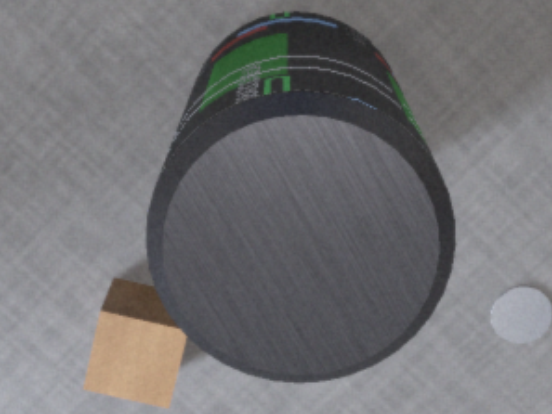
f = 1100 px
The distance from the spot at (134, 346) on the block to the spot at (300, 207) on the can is 13.1 cm.
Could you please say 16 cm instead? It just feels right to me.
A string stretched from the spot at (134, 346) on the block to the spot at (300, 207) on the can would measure 13.1 cm.
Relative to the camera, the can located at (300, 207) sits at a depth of 22.7 cm.
